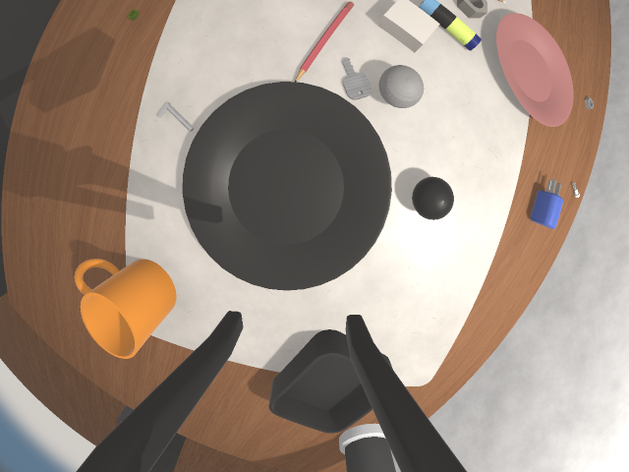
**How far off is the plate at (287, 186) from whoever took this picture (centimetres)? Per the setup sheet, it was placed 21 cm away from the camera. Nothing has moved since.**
Relative to the camera, the plate at (287, 186) sits at a depth of 21 cm.

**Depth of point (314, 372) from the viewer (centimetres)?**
The distance between the lens and point (314, 372) is 27 cm.

